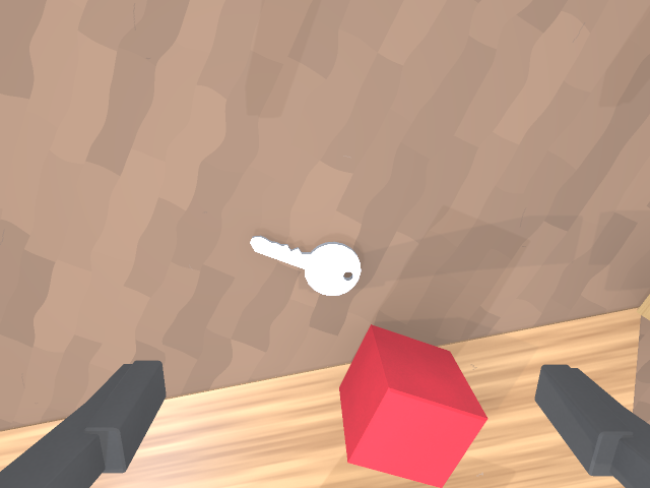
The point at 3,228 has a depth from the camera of 0.16 m.
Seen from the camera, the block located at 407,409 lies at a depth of 0.144 m.
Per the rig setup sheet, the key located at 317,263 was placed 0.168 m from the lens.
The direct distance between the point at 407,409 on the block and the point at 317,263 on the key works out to 0.064 m.
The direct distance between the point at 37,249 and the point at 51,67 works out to 0.07 m.
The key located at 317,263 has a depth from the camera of 0.168 m.
